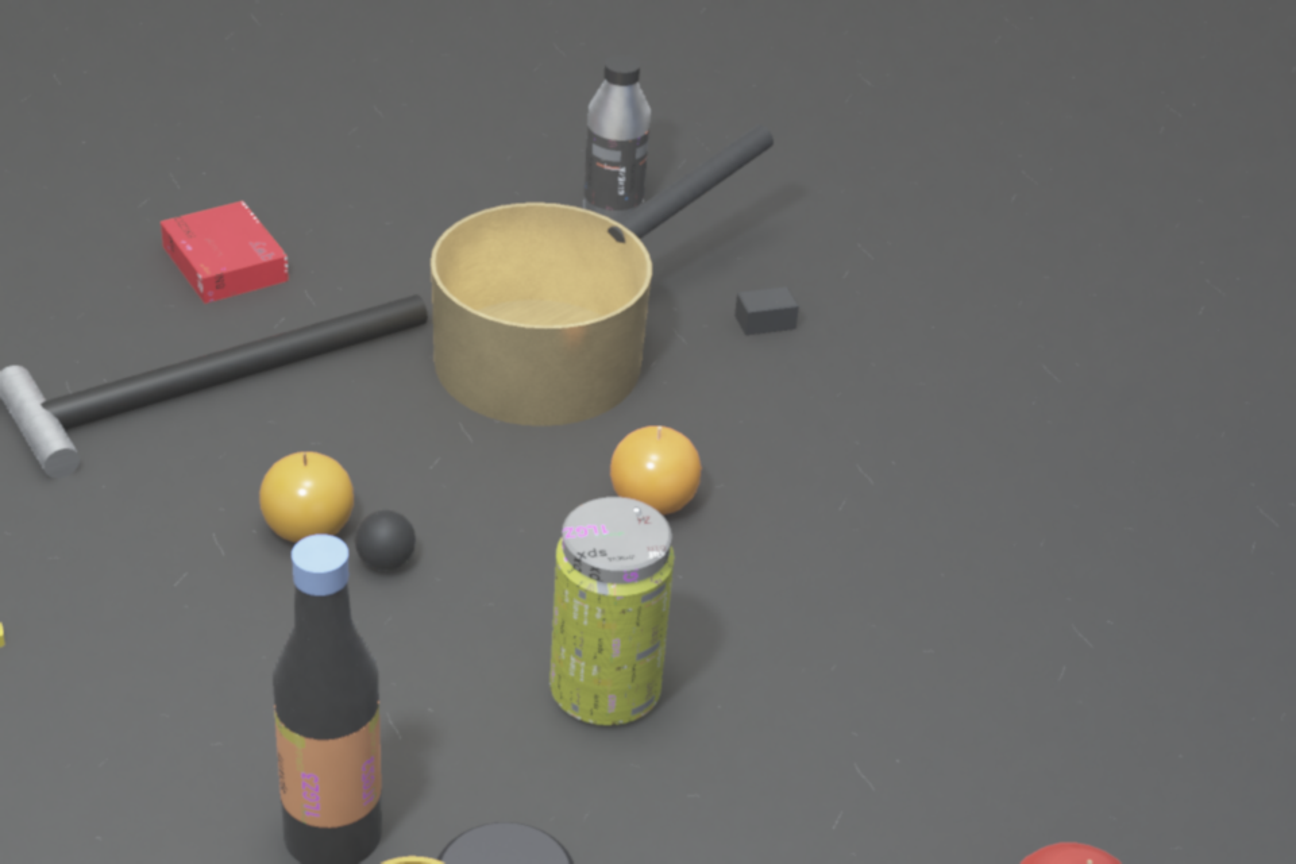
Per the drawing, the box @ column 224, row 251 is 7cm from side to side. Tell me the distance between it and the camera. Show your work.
Physical span ~ 7.0 cm (as stated)
Edges: (177, 264), (272, 238)
Span in pixels = sqrt((272 - 177)**2 + (264 - 238)**2) = 98 px
Focal length ~ 2060 px
Distance from the camera = focal length * physical span / span in pixels = 2060 * 7.0 / 98 = 147.1 cm
